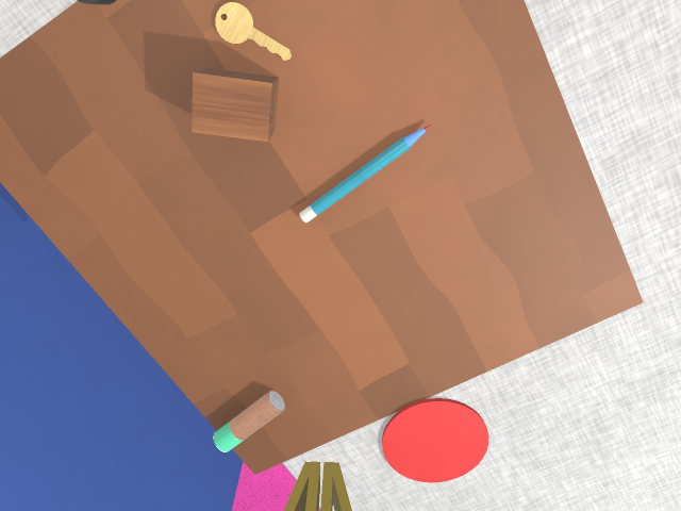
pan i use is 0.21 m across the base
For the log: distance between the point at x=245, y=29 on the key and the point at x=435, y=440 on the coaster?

0.377 m.

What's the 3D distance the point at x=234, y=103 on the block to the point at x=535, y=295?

0.274 m.

